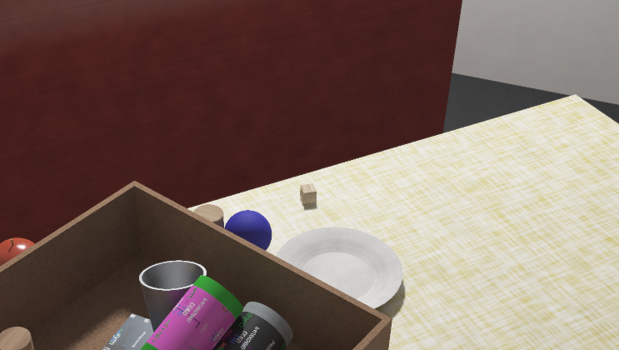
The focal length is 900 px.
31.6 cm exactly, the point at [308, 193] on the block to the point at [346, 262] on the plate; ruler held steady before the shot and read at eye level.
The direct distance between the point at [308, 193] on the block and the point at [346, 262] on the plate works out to 31.6 cm.
